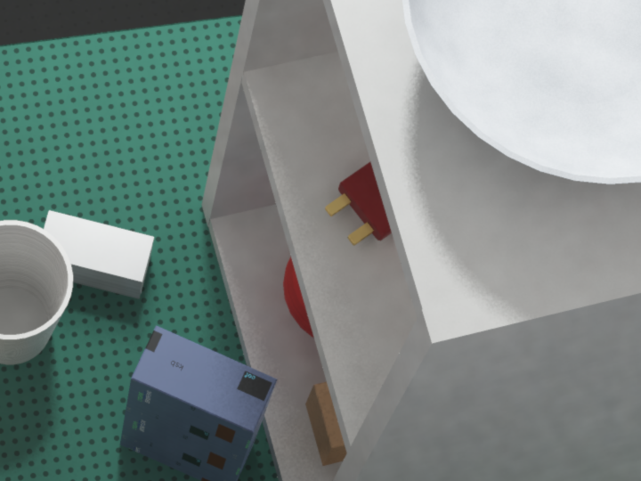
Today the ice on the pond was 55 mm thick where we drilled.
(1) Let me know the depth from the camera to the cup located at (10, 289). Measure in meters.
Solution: Around 1.82 m
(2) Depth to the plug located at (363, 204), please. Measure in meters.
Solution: Around 1.55 m
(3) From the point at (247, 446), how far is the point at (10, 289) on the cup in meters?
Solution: Around 0.25 m
